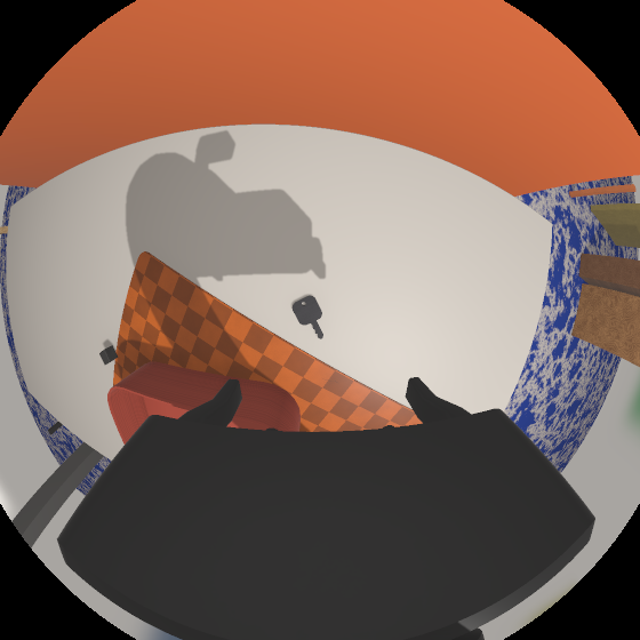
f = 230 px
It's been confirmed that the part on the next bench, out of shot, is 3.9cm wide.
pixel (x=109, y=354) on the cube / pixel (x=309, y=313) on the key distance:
29.4cm.
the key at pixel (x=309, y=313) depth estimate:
22.6cm.
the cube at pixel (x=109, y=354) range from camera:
22.5cm.
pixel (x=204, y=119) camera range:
23.1cm.
